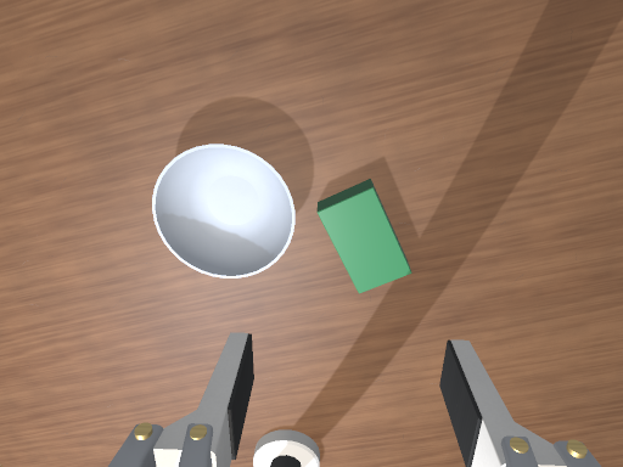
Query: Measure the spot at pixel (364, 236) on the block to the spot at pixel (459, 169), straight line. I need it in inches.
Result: 4.5 inches
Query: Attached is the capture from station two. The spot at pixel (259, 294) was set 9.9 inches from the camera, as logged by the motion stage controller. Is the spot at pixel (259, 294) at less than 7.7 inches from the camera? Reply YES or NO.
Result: NO
